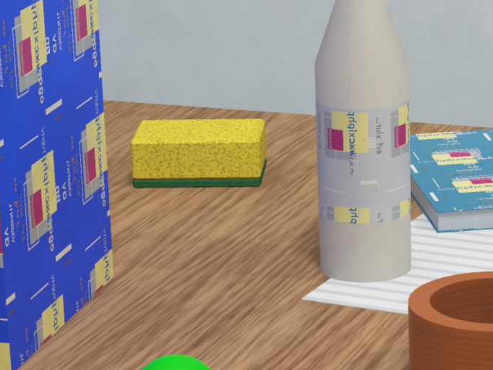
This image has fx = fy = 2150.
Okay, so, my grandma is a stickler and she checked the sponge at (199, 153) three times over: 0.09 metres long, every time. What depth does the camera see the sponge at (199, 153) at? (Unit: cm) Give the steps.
Actual span = 9.0 cm, as given
Opposite edges: (131, 154), (265, 152)
Span in the image = √((265 - 131)² + (154 - 152)²) = 134 px
Distance from the camera = focal length × actual span / span in the image = 2150 × 9.0 / 134 = 144.4 cm
